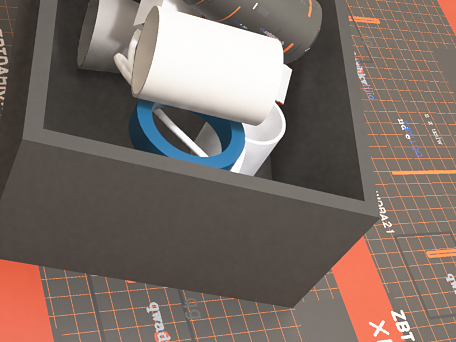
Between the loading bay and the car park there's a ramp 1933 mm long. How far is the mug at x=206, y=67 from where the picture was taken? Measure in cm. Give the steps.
True size ~ 7.7 cm
Opposite edges: (196, 111), (218, 23)
Size in the image = sqrt((218 - 196)**2 + (111 - 23)**2) = 91 px
Focal length ~ 870 px
Depth = focal length * true size / size in the image = 870 * 7.7 / 91 = 73.6 cm
